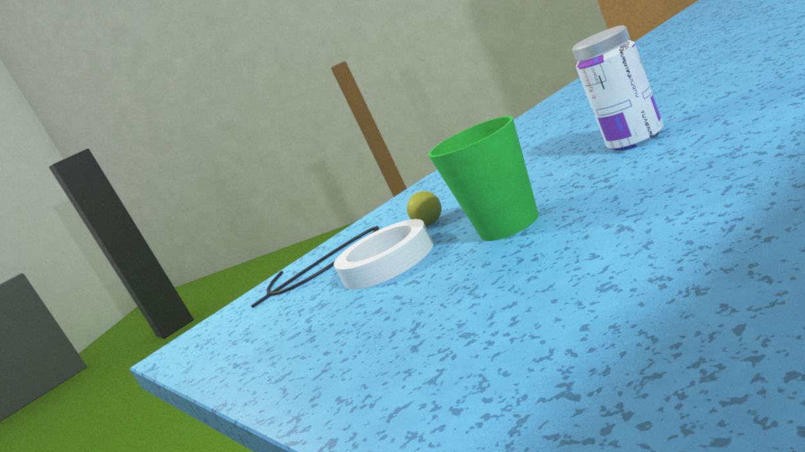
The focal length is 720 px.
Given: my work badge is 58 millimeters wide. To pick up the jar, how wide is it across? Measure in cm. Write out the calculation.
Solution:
Depth ≈ 74.5 cm
Edge pixels: (588, 100), (647, 78)
Size in the image = sqrt((647 - 588)^2 + (100 - 78)^2) = 63 px
Actual size = depth * size in the image / focal length = 74.5 * 63 / 720 = 6.5 cm
